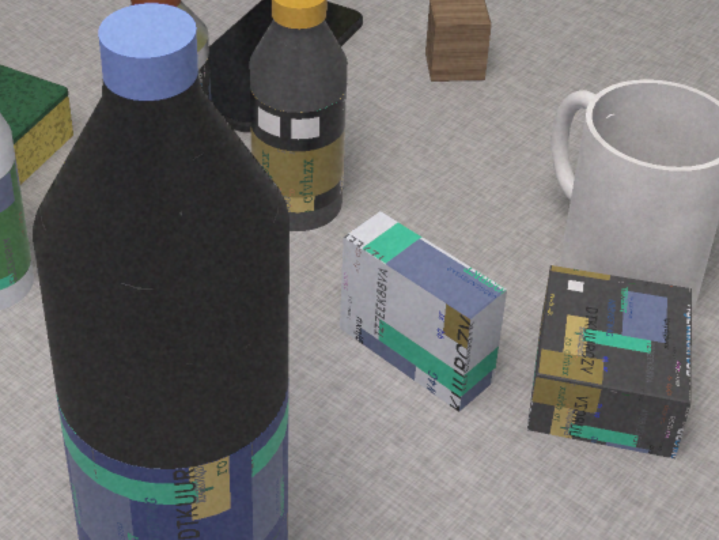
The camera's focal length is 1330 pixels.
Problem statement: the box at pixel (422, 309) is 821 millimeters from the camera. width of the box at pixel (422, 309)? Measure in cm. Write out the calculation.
Distance from the camera ≈ 82.1 cm (given)
Opposite edges: (342, 257), (496, 359)
Apparent size = √((496 - 342)² + (359 - 257)²) = 185 px
True size = distance from the camera × apparent size / focal length = 82.1 × 185 / 1330 = 11.4 cm
